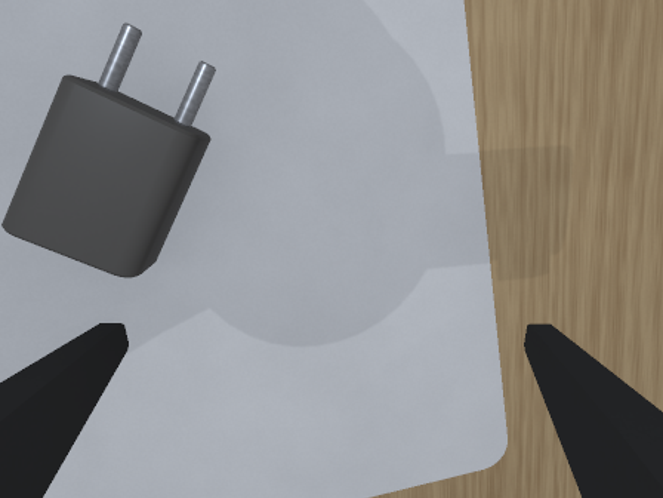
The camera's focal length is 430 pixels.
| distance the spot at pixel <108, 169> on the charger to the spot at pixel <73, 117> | 0.013 m |
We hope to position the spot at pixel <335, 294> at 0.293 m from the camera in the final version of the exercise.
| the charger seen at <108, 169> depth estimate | 0.102 m |
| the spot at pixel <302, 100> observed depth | 0.12 m |
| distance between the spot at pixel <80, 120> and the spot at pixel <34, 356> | 0.075 m |
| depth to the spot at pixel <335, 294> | 0.135 m |
